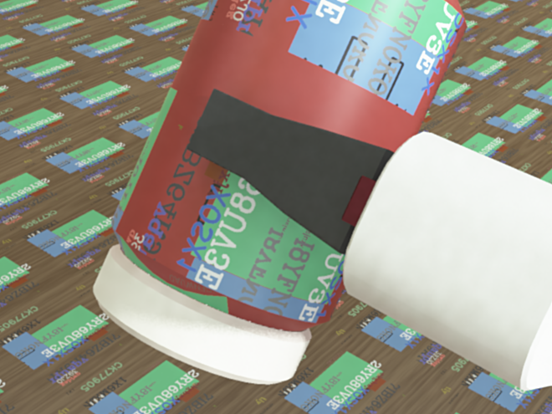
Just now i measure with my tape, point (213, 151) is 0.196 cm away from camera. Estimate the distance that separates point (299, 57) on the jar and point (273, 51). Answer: 0.006 metres
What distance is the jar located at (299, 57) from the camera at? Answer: 0.202 metres
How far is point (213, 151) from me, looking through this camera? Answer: That 0.196 cm doesn't fit this picture. I'd estimate 0.196 metres.
